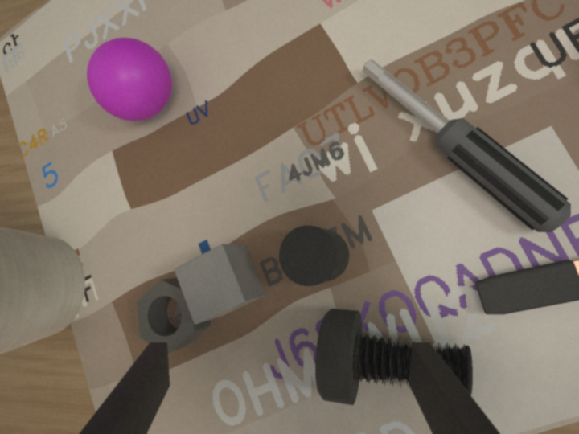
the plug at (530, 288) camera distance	160 millimetres
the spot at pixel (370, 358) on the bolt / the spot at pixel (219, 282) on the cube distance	73 millimetres
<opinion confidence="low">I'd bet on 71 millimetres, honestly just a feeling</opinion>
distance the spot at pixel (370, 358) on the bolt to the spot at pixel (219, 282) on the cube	73 millimetres
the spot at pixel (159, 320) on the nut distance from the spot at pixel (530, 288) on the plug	177 millimetres
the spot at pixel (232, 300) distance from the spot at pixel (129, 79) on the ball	120 millimetres
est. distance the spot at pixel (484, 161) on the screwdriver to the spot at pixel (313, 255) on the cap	80 millimetres
